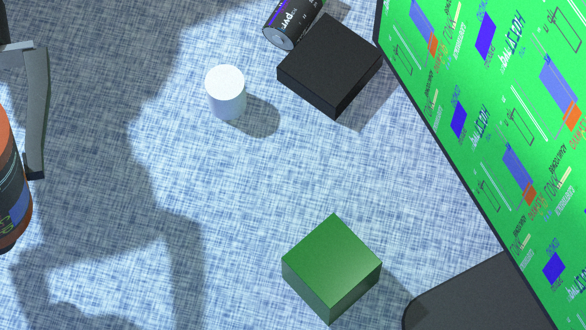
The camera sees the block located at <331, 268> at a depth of 83.8 cm.
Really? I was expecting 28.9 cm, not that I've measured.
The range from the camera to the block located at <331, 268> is 83.8 cm.
